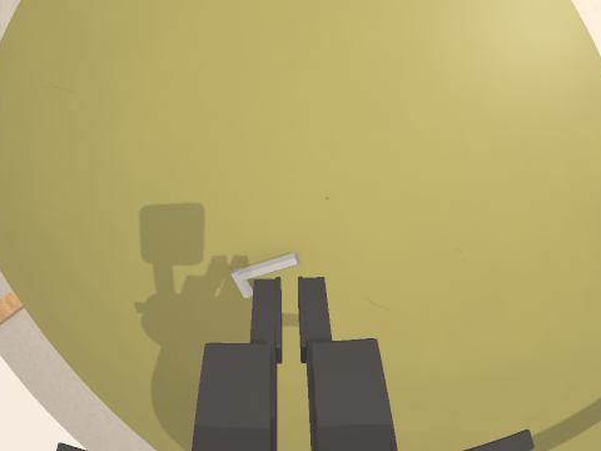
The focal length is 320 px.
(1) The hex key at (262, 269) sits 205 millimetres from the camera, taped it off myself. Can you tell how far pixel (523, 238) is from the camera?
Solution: 168 millimetres
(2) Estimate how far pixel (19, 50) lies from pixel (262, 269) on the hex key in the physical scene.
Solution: 309 millimetres
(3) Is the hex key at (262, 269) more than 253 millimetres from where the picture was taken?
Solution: Nope
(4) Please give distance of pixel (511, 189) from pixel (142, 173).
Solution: 240 millimetres
